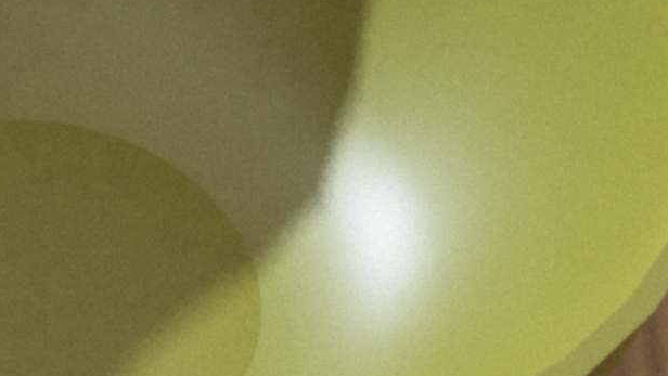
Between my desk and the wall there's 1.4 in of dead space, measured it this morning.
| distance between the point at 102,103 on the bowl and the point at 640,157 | 3 in |
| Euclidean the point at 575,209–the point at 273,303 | 2 in |
